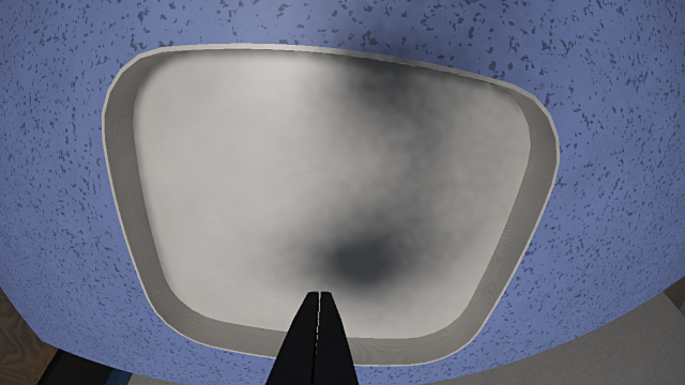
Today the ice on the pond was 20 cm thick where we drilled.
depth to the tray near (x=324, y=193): 15.5 cm.
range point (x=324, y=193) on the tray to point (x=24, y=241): 35.7 cm.
